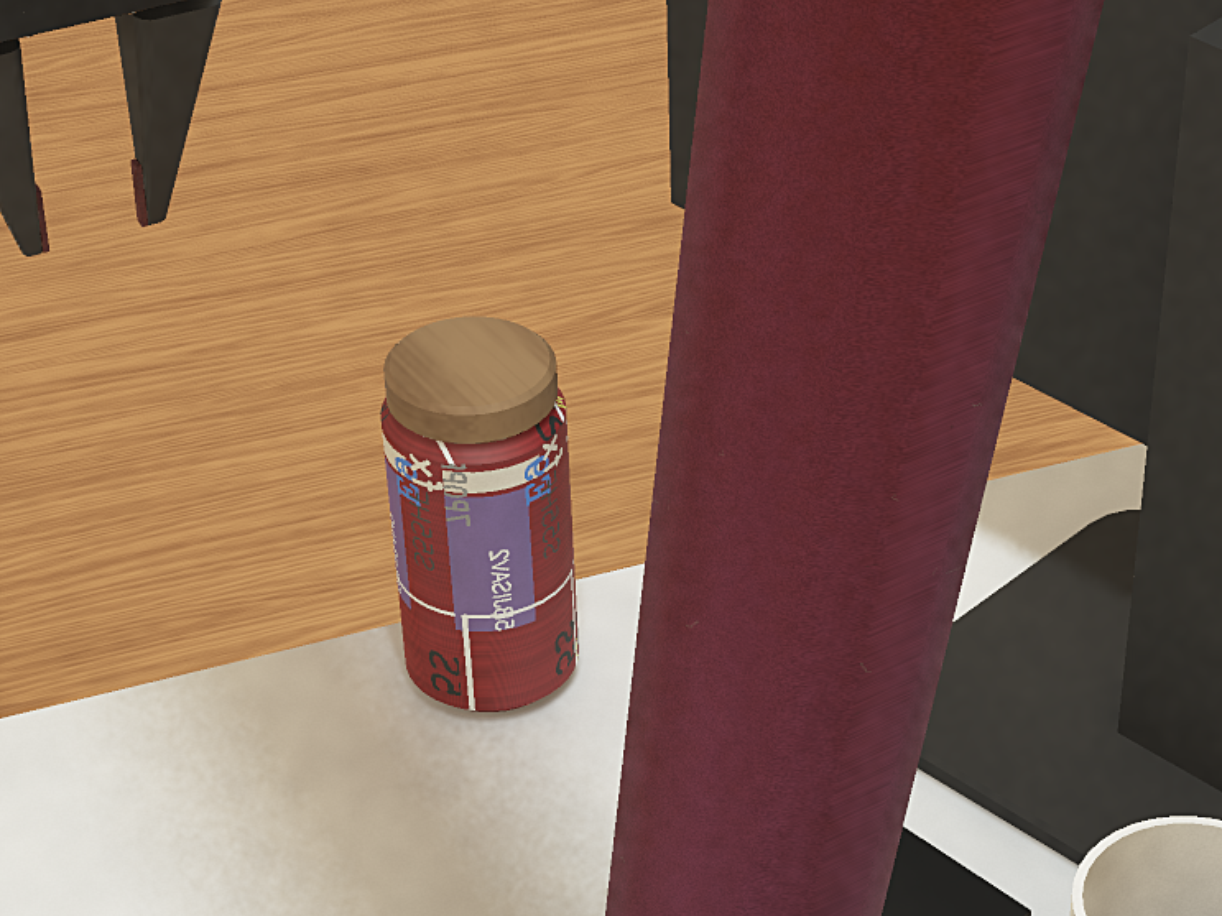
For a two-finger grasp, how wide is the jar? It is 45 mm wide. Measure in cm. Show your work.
True span = 4.5 cm (from the question)
No estimate is needed, so the answer is 4.5 cm.
